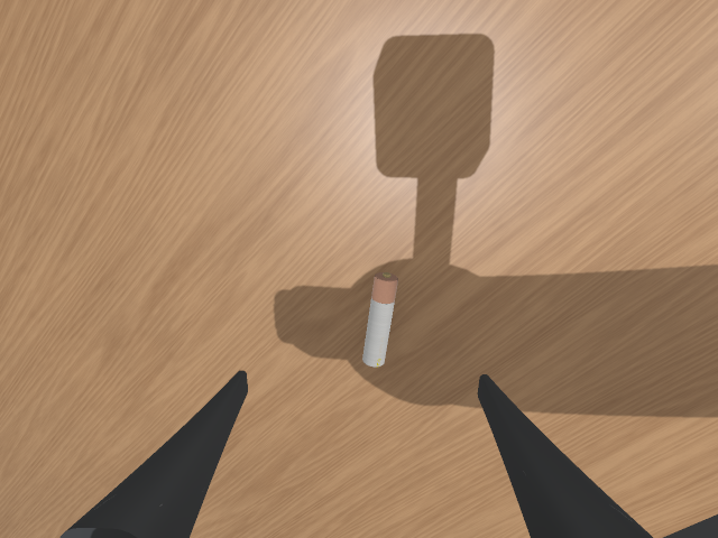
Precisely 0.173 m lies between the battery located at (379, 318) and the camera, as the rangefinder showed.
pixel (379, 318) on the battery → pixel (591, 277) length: 0.09 m
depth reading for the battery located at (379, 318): 0.173 m
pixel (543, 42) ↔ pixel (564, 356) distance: 0.129 m
